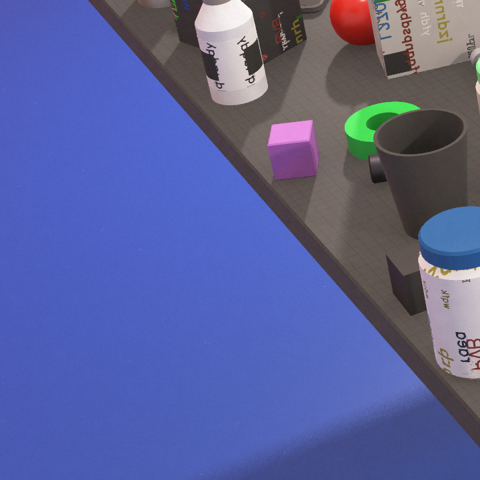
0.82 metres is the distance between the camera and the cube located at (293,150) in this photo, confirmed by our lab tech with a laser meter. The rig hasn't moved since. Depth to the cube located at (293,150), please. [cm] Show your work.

Depth ≈ 82.0 cm, as given
There's nothing to calculate: the depth is 82.0 cm.
